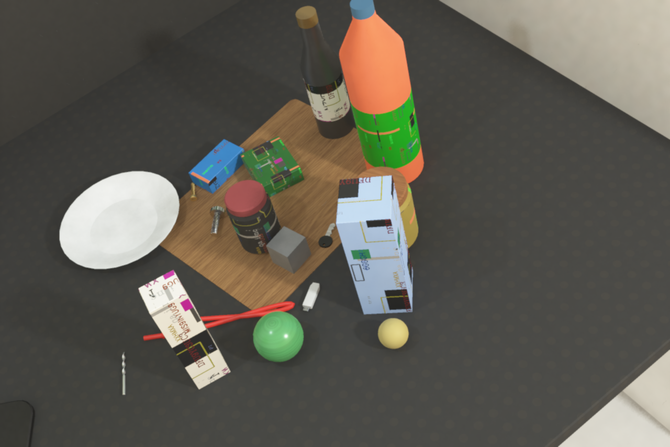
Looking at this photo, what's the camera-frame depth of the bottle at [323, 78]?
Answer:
Around 1.32 metres.
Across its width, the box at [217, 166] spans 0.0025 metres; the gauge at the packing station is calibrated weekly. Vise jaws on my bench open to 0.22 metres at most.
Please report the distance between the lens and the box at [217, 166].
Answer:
Around 1.39 metres.
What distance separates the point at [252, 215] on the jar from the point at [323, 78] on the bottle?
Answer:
Around 0.25 metres.
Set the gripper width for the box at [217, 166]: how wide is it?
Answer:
That 0.0025 metres doesn't fit this picture. I'd estimate 0.05 metres.
